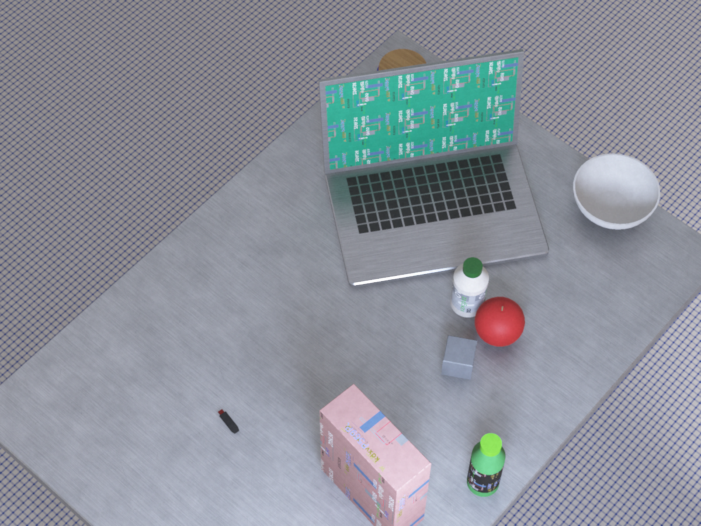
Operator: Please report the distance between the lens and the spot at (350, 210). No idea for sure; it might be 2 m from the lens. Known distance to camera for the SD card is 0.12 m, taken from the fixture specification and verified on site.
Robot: ~2.41 m.
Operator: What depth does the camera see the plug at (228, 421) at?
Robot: ~2.22 m.
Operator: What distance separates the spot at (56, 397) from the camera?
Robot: ~2.24 m.
